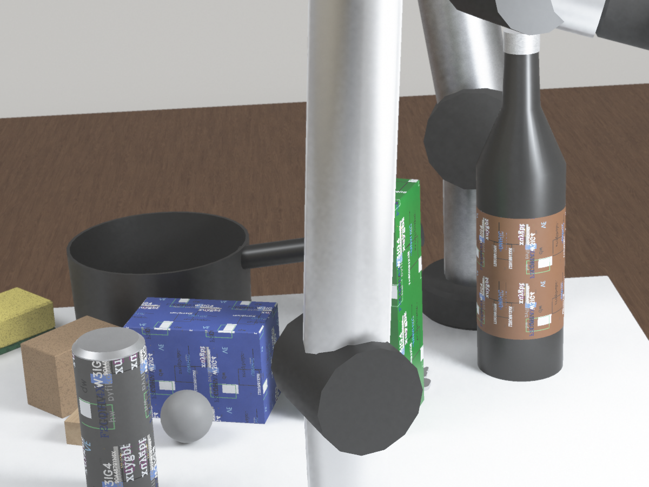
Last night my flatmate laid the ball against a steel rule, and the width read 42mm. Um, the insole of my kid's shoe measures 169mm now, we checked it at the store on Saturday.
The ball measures 42mm across.
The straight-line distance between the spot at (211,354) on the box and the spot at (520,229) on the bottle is 279mm.
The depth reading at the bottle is 1229mm.
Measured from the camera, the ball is 1174mm away.
